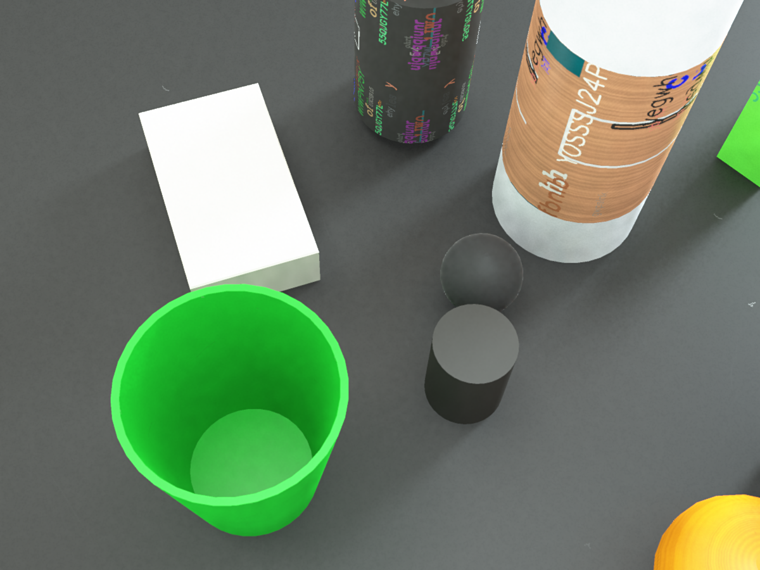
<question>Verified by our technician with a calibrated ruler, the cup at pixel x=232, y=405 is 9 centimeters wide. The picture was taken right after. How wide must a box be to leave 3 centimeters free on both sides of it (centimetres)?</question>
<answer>15 centimeters.</answer>
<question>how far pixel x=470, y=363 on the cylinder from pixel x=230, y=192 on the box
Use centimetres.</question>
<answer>15.2 centimeters.</answer>
